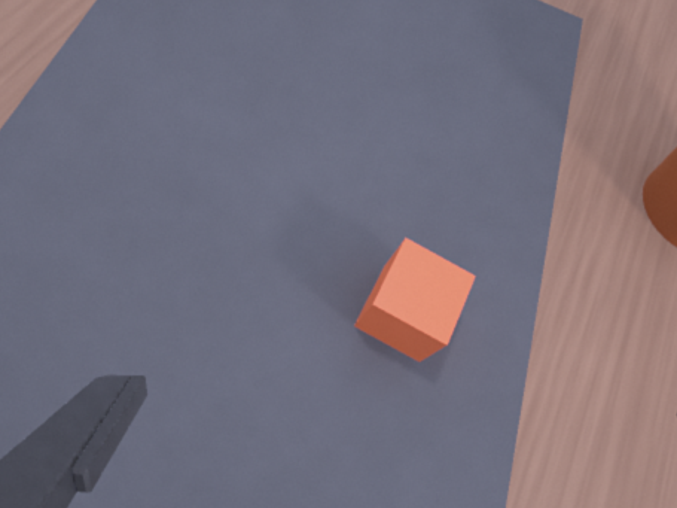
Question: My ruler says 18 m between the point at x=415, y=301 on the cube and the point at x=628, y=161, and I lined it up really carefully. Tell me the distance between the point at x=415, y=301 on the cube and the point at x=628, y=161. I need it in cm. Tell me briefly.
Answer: Roughly 18.5 centimeters. The 18 m figure must have the wrong number or unit.

